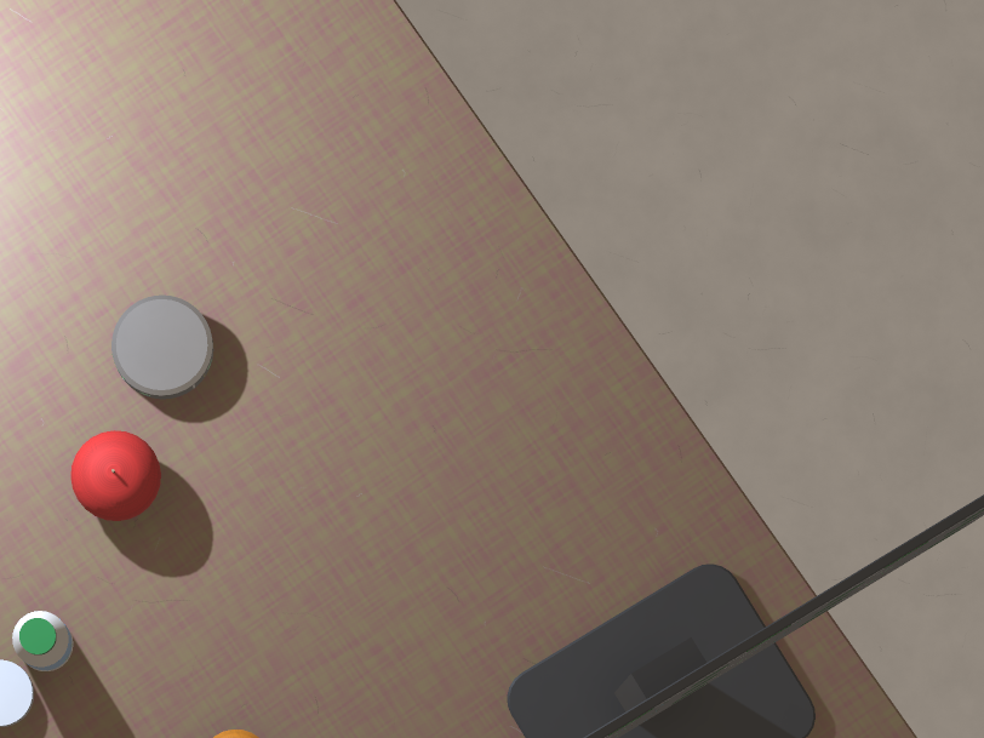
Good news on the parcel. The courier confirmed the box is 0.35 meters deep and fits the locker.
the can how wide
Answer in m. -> 0.08 meters.
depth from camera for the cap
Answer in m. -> 4.05 meters.
